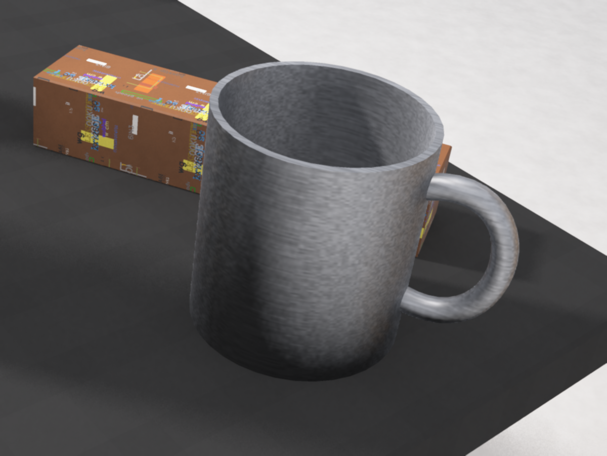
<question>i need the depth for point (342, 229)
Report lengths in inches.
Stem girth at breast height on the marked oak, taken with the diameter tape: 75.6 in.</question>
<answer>Measured from the camera, point (342, 229) is 13.7 in away.</answer>
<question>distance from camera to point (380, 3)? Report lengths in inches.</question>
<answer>The camera is separated from point (380, 3) by 129.2 in.</answer>
